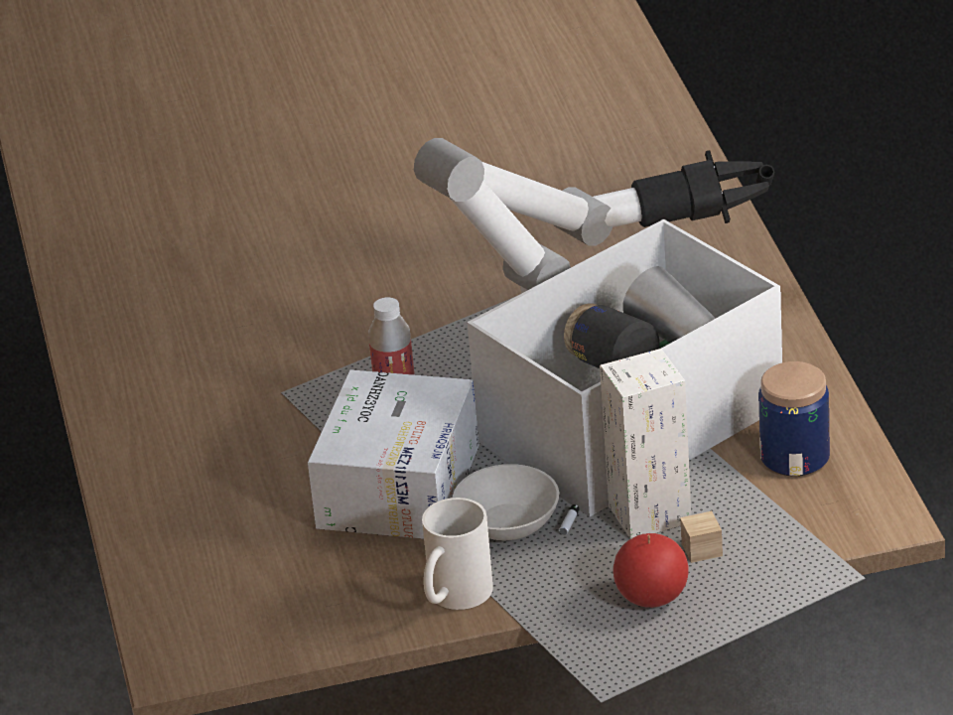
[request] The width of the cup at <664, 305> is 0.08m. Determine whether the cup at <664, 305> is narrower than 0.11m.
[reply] yes
